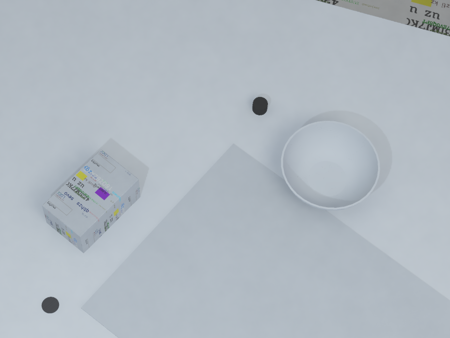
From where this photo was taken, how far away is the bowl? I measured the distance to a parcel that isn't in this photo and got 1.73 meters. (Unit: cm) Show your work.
True size ≈ 15.5 cm
Edges: (281, 165), (379, 165)
Size in pixels = 379 − 281 = 98 px
Focal length ≈ 1090 px
Distance from the camera = focal length × true size / size in pixels = 1090 × 15.5 / 98 = 172.4 cm
